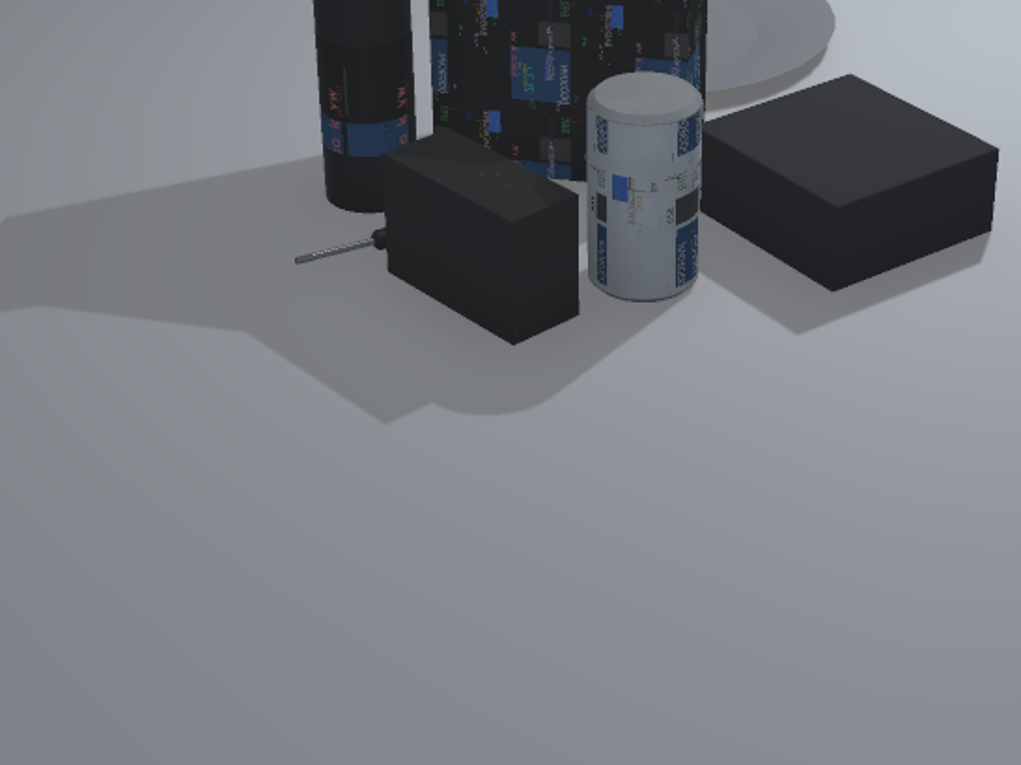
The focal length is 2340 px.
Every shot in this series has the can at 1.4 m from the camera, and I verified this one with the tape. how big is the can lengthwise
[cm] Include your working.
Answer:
Distance ≈ 140.0 cm (from the question)
Edges: (643, 73), (643, 301)
Size in pixels = 301 - 73 = 228 px
True size = distance × size in pixels / focal length = 140.0 × 228 / 2340 = 13.6 cm
